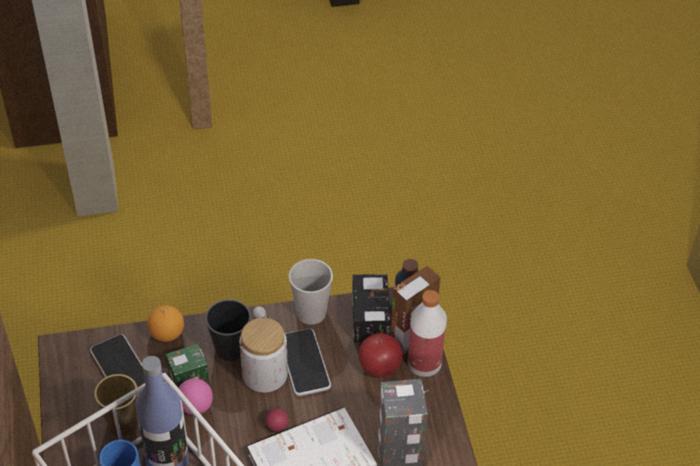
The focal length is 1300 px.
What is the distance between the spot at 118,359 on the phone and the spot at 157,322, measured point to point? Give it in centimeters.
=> From the spot at 118,359 on the phone to the spot at 157,322 it is 10 centimetres.
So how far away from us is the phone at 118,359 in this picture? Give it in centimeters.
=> Along the camera's viewing axis, the phone at 118,359 is 247 centimetres out.
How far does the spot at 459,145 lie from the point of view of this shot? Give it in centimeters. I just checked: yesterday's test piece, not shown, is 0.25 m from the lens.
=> Relative to the camera, the spot at 459,145 sits at a depth of 422 centimetres.
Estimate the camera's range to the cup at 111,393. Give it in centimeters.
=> Measured from the camera, the cup at 111,393 is 236 centimetres away.
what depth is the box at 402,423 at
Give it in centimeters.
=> Measured from the camera, the box at 402,423 is 219 centimetres away.
